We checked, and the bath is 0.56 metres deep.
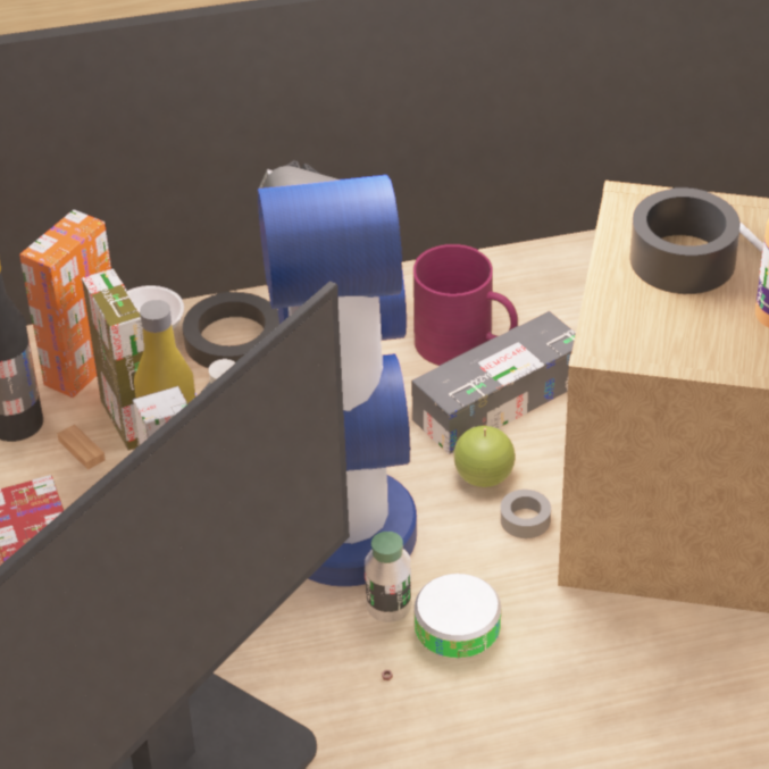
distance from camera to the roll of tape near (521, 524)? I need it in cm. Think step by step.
True size ≈ 5.1 cm
Edge pixels: (500, 513), (550, 513)
Apparent size = 550 − 500 = 50 px
Focal length ≈ 2040 px
Depth = focal length × true size / apparent size = 2040 × 5.1 / 50 = 208.1 cm
